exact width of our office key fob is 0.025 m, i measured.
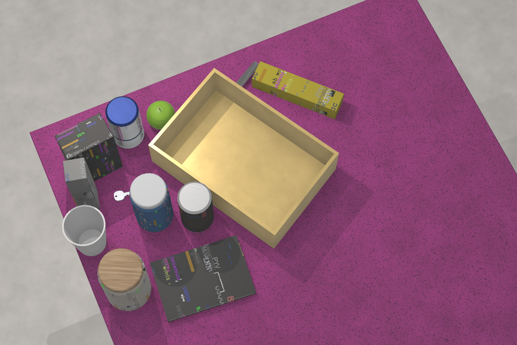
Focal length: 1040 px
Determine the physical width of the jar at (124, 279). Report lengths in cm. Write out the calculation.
Distance from the camera ≈ 191.7 cm
Endpoints: (103, 290), (145, 269)
Size in pixels = √((145 − 103)² + (290 − 269)²) = 47 px
Real size = distance from the camera × size in pixels ÷ focal length = 191.7 × 47 ÷ 1040 = 8.7 cm
